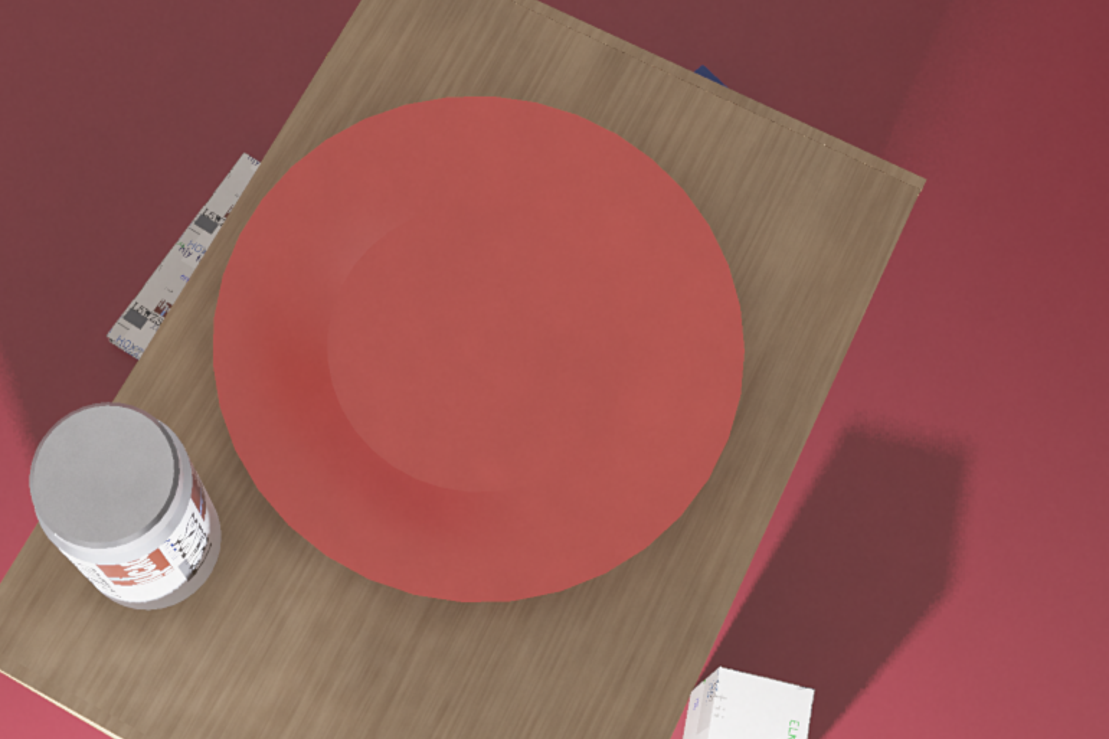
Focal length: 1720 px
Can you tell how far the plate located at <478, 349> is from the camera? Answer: Its depth is about 80.7cm.
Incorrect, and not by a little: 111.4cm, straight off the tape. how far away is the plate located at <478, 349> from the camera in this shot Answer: 111.4cm from the camera.
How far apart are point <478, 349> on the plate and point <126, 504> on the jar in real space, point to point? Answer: Straight line: 29.4cm.
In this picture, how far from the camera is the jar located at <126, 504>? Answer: The depth is 89.9cm.
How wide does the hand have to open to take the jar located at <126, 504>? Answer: 8.5cm wide.
